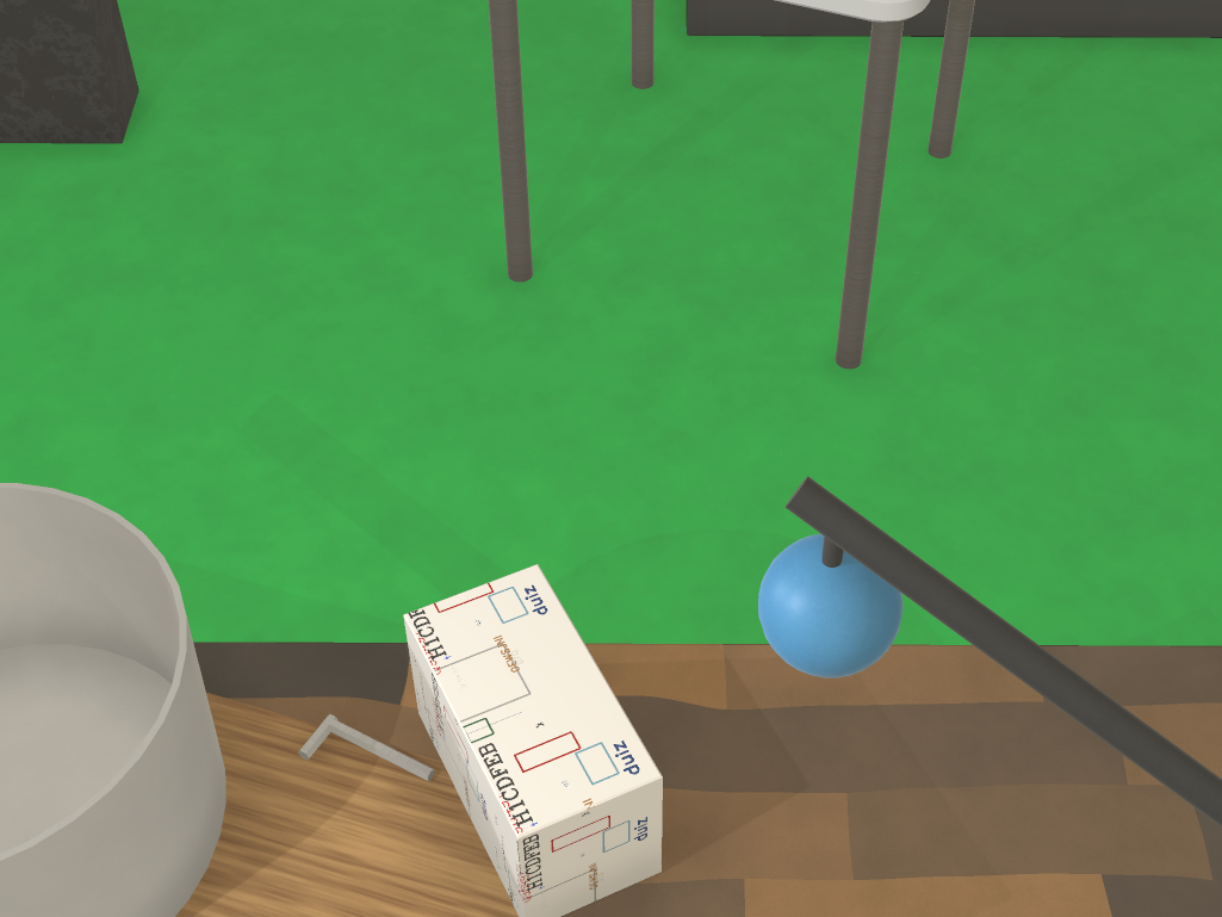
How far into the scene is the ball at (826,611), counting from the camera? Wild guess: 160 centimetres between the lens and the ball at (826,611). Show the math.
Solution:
True span ≈ 2.6 cm
Edge pixels: (766, 571), (882, 655)
Apparent span = sqrt((882 - 766)^2 + (655 - 571)^2) = 143 px
Focal length ≈ 1830 px
Distance = focal length * true span / apparent span = 1830 * 2.6 / 143 = 33.3 cm
